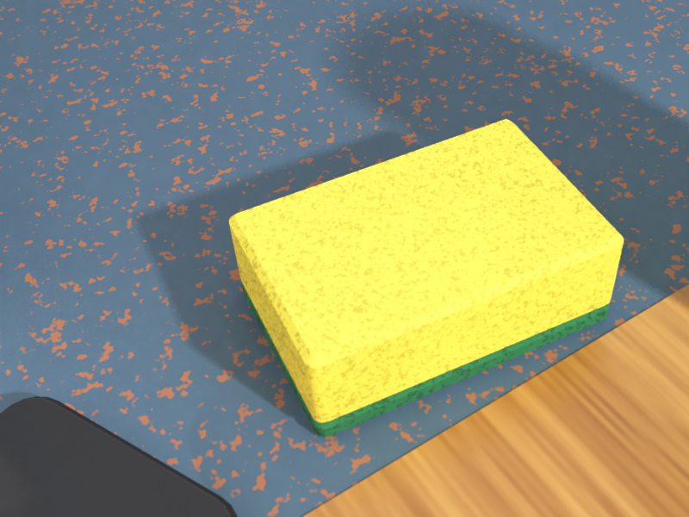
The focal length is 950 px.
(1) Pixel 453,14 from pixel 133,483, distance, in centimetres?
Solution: 23.7 cm.
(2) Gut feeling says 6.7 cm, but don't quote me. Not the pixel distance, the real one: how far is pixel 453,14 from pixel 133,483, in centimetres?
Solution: 23.7 cm.
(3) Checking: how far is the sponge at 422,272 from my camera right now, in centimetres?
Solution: 24.4 cm.
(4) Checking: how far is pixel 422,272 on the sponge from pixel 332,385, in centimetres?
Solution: 3.7 cm.
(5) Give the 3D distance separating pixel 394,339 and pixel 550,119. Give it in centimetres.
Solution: 13.8 cm.
